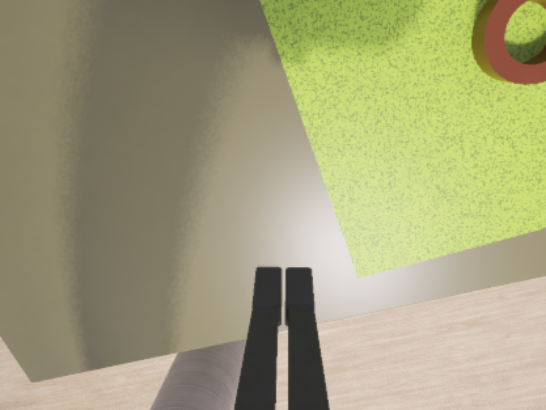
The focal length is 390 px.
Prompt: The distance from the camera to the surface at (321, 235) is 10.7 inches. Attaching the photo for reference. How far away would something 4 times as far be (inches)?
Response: 42.8

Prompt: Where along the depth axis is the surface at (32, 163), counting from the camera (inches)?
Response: 11

